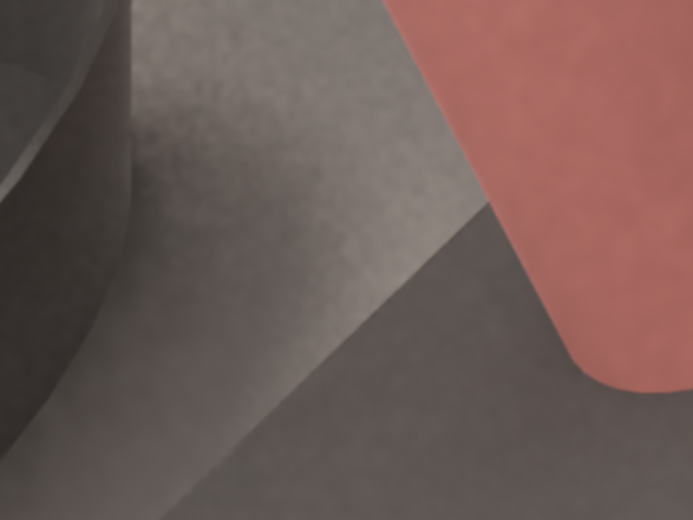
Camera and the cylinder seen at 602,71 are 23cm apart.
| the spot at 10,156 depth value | 34.5cm |
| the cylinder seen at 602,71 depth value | 23cm |
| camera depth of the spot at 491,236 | 28.7cm |
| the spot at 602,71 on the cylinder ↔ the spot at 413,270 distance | 6.2cm |
